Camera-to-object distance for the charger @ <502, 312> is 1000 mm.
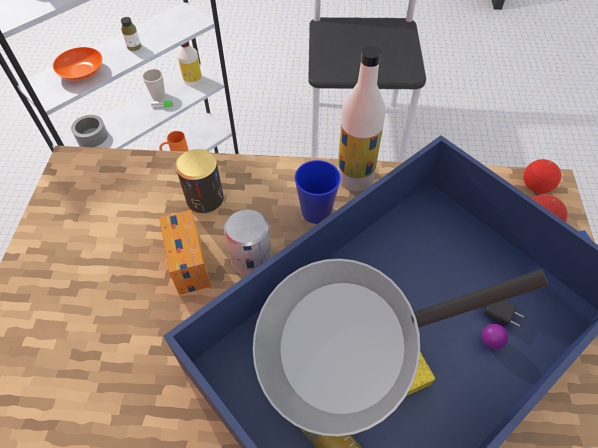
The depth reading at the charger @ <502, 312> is 1000 mm.
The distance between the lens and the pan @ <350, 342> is 877 mm.
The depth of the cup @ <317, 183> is 1155 mm.
